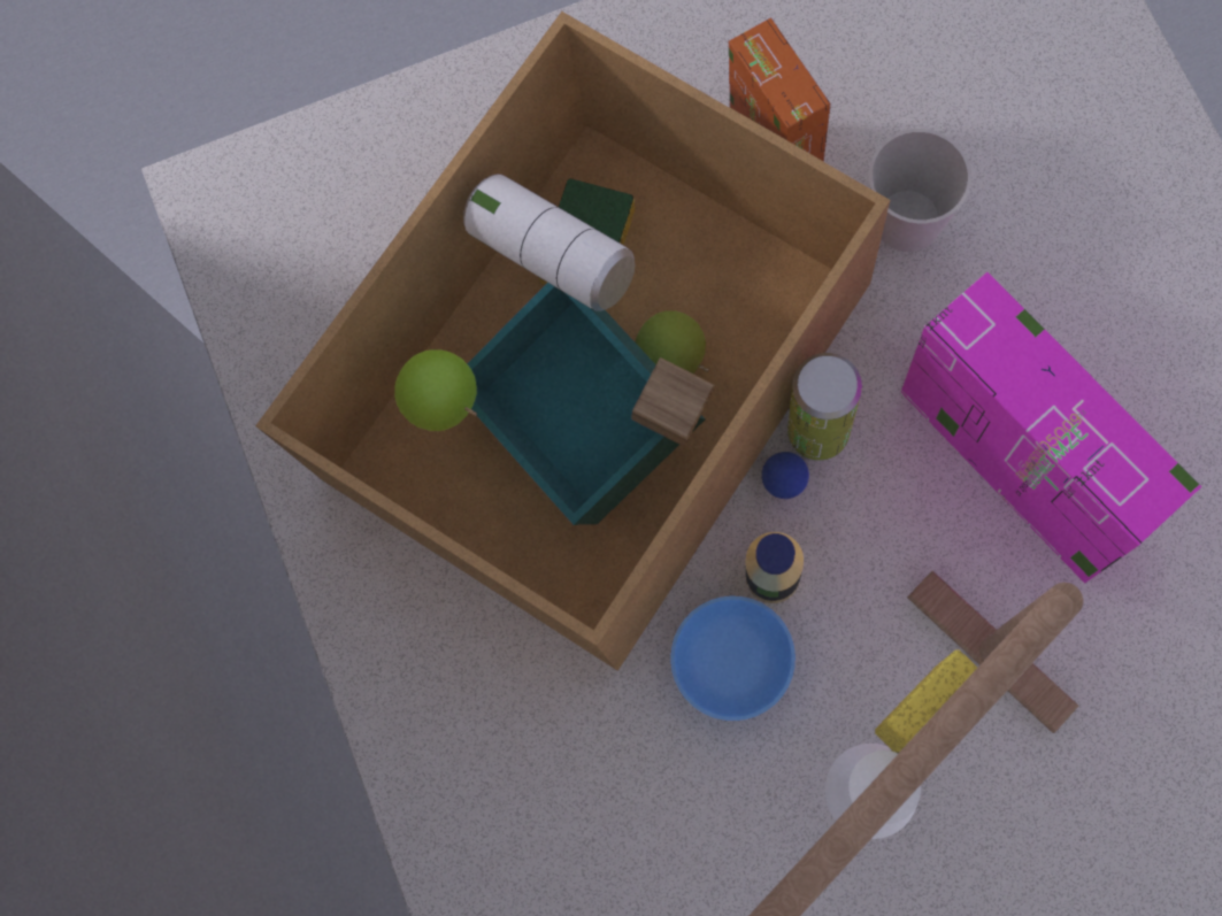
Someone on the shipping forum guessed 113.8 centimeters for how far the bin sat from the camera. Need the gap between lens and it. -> 117.4 centimeters.
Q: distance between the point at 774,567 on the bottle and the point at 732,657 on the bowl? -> 12.3 centimeters.
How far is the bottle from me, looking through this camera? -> 107 centimeters.
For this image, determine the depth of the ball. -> 115.7 centimeters.
